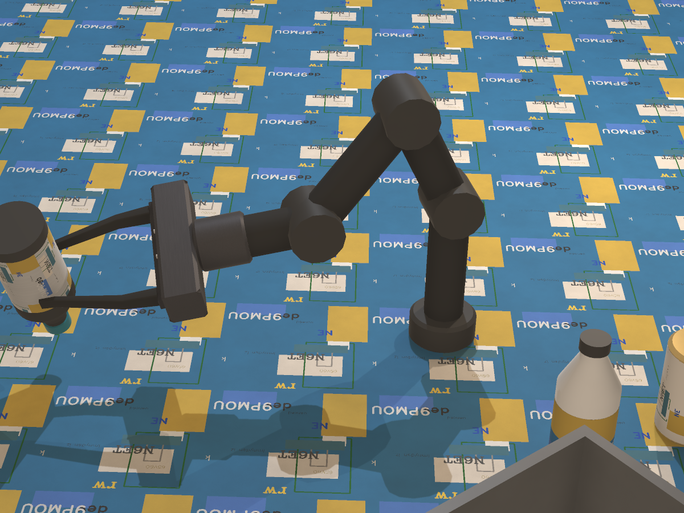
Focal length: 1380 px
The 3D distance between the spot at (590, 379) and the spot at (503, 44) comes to 1.15 m.
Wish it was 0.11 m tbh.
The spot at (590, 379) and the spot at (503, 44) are 1.15 m apart.
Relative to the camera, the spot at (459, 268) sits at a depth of 1.55 m.
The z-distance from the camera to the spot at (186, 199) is 1.48 m.
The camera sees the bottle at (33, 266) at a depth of 1.4 m.
